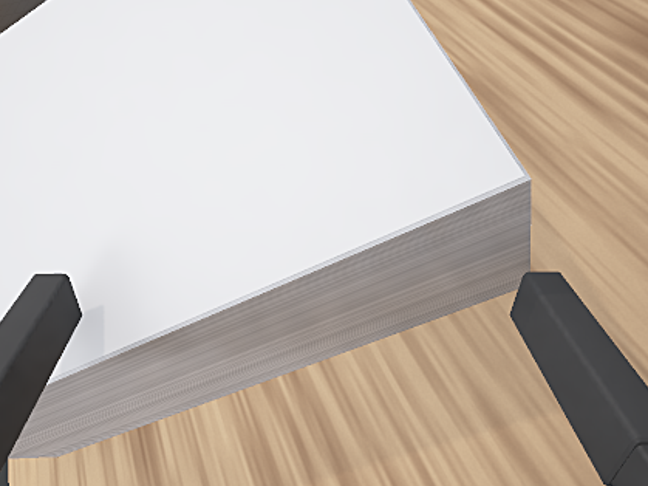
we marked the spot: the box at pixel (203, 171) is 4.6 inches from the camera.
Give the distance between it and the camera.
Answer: The answer is 4.6 inches.
